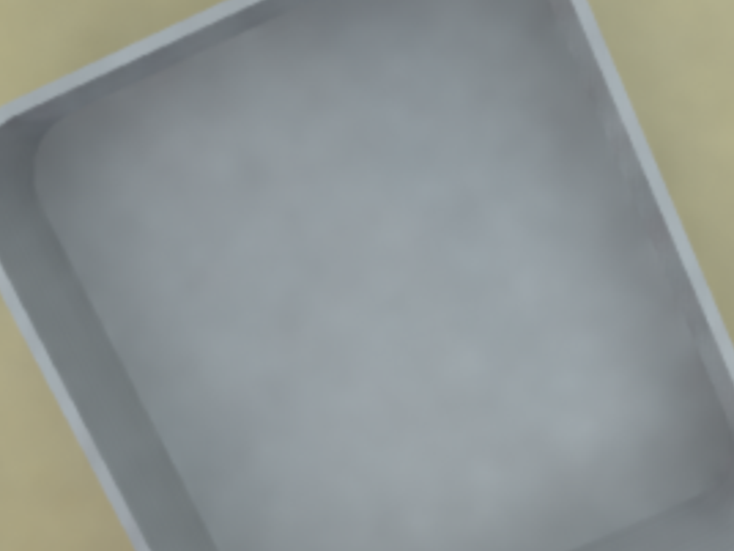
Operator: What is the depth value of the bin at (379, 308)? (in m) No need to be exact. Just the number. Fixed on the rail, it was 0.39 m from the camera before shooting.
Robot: 0.39
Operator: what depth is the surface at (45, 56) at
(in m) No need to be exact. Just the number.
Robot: 0.39
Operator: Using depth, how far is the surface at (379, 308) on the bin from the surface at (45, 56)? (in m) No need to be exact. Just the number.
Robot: 0.15
